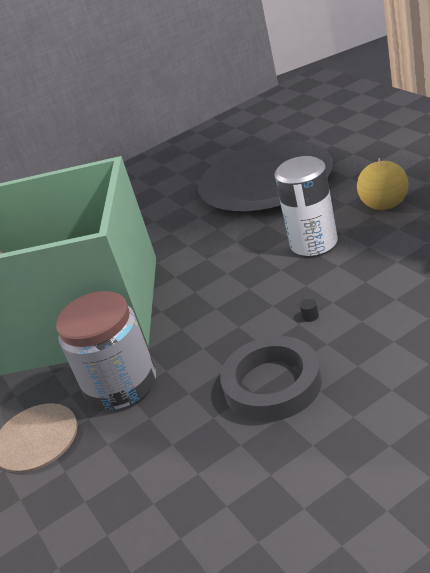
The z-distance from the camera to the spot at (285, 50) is 402.1 cm.
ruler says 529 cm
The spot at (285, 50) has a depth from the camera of 529 cm.
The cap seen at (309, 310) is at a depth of 120.2 cm.
